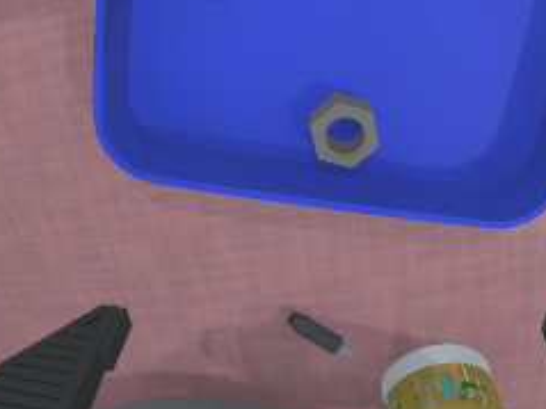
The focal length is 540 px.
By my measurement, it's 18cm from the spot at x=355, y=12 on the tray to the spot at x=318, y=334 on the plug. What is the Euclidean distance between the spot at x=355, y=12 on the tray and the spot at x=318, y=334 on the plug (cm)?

The answer is 18 cm.

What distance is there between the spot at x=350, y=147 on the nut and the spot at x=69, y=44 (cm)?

14.5 cm

